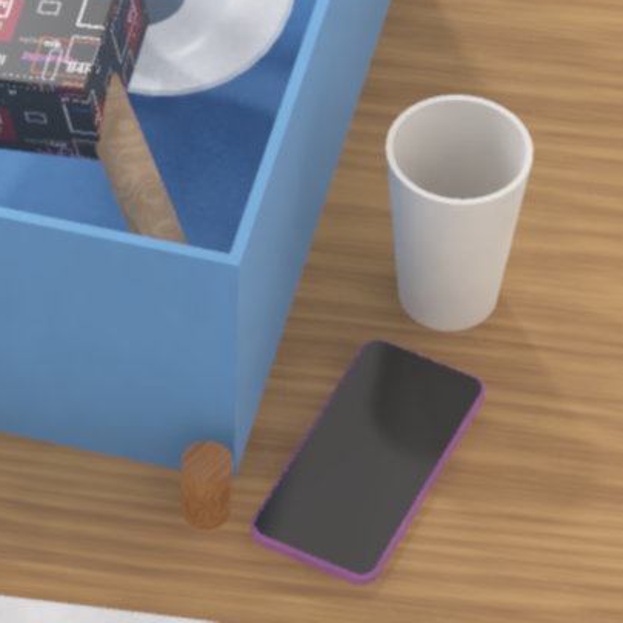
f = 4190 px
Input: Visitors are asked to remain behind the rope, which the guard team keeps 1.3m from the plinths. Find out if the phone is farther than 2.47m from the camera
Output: No.
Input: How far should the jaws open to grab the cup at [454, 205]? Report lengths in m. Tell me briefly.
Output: roughly 0.06m
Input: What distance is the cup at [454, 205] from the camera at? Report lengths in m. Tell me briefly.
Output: I'd say 2.12m.
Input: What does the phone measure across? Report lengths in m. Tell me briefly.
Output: 0.07m
